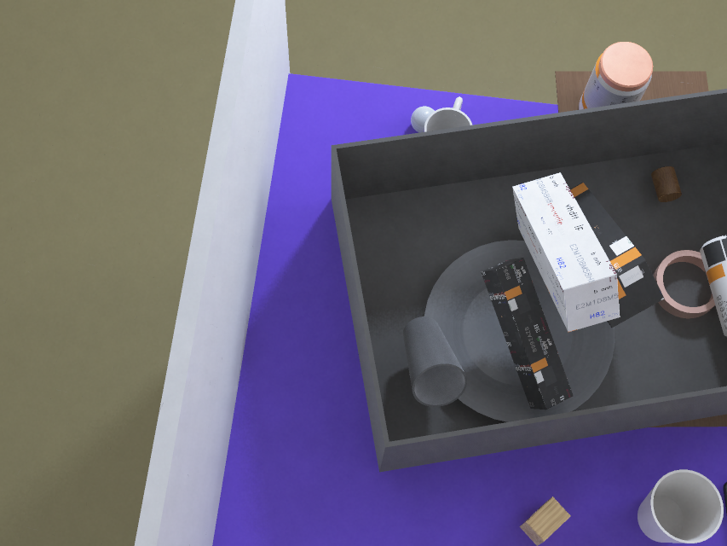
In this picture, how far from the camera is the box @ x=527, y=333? 1.42 m, roughly.
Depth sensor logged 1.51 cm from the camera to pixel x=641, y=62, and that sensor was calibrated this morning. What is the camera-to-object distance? 1.51 cm can't be right. It looks like about 1.51 m.
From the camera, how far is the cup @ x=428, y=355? Its depth is about 1.38 m.
